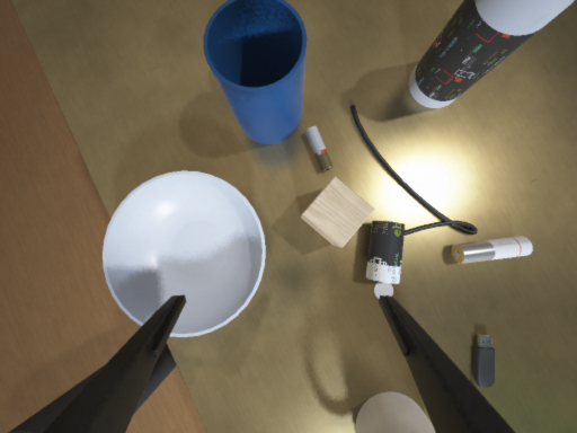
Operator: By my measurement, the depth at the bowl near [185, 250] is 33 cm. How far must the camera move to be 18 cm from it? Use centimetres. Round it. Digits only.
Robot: 15
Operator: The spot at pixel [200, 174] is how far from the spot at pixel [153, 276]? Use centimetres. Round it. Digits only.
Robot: 15
